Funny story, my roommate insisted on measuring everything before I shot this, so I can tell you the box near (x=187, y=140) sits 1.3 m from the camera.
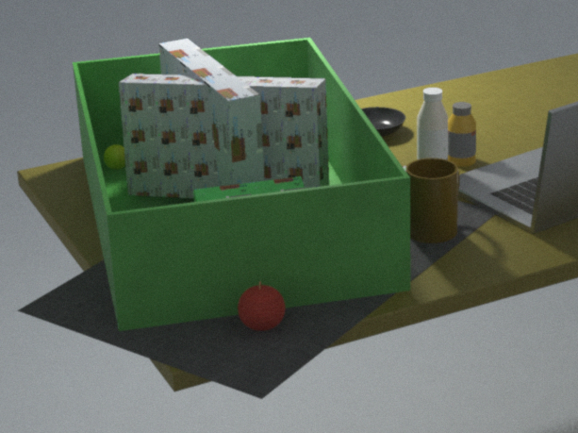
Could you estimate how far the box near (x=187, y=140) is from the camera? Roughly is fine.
1.3 m.
